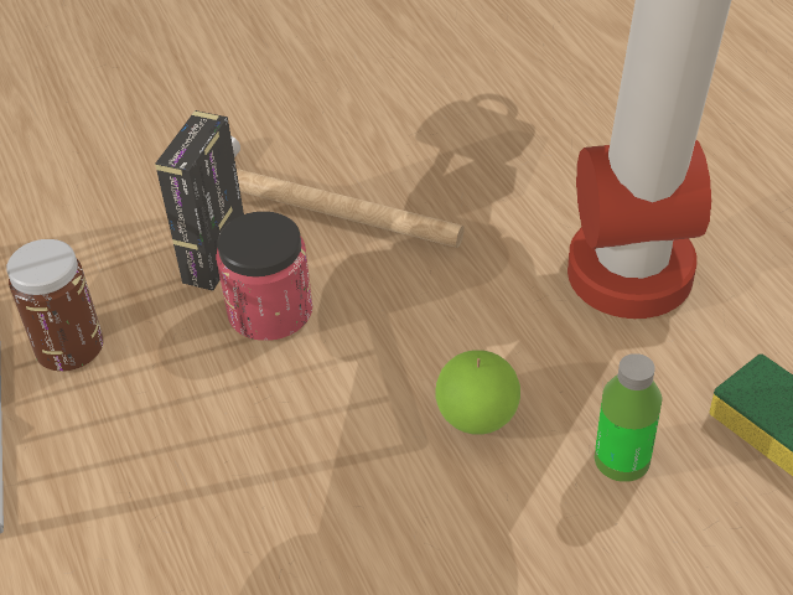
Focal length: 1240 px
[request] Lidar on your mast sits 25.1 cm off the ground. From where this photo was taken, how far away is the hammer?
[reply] ~136.2 cm
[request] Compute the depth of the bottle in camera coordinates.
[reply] ~106.2 cm
